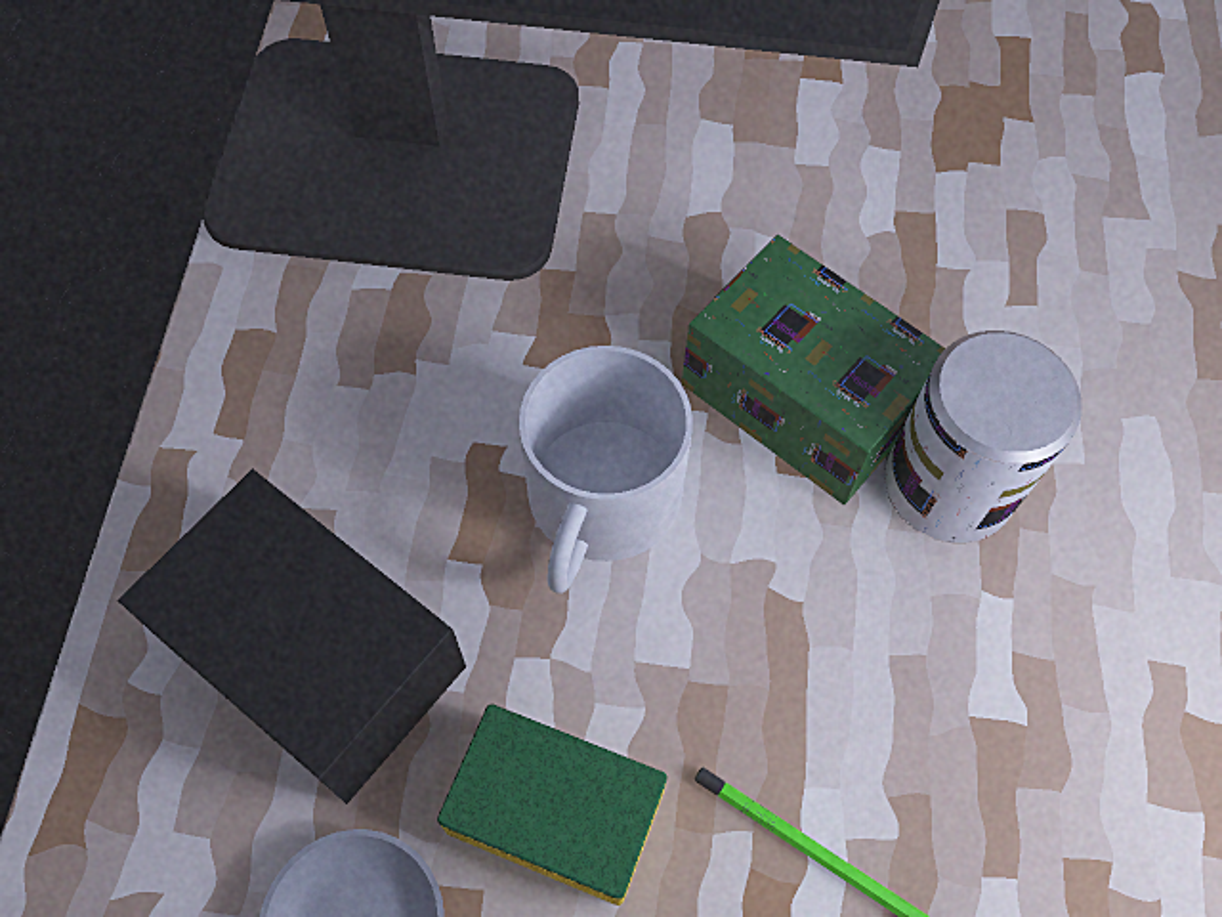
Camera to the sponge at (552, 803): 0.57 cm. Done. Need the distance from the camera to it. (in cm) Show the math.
0.57 cm can't be right, so I'll go by the picture.
Real size ≈ 6.4 cm
Endpoints: (527, 867), (579, 738)
Size in the image = √((579 - 527)² + (867 - 738)²) = 139 px
Focal length ≈ 1200 px
Depth = focal length · real size / size in the image = 1200 · 6.4 / 139 = 55.3 cm
